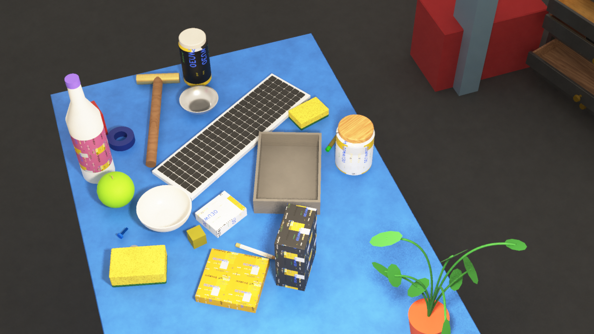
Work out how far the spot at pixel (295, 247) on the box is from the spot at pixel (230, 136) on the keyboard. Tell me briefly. It's about 0.47 m.
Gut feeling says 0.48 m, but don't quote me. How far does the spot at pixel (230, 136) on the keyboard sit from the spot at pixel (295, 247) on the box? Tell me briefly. I get 0.47 m.
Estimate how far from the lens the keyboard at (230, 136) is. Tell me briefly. The camera is 1.98 m from the keyboard at (230, 136).
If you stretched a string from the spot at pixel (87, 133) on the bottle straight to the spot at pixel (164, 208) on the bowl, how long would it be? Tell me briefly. Just about 0.24 m.
